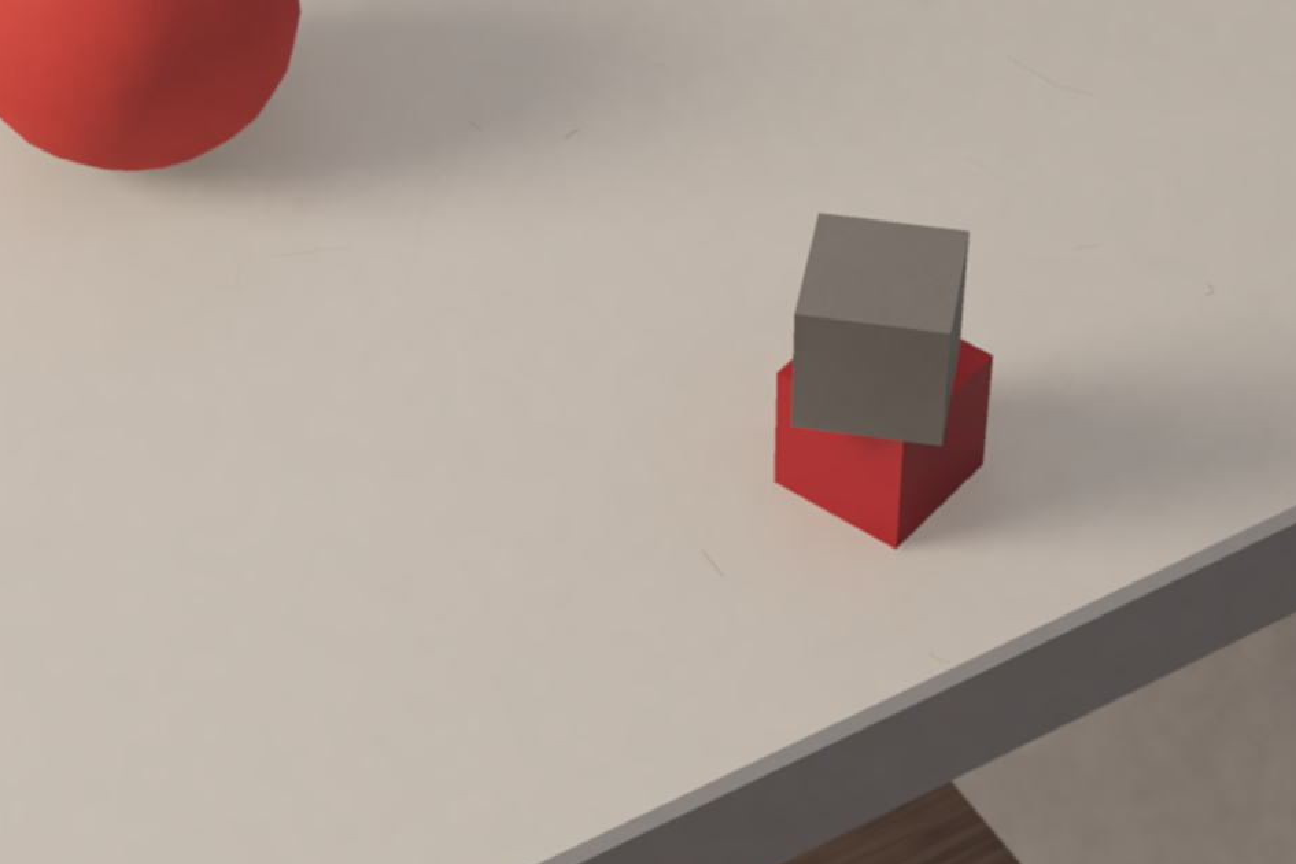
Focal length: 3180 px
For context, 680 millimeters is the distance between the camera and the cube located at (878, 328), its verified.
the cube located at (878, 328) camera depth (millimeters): 680
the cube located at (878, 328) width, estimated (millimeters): 36
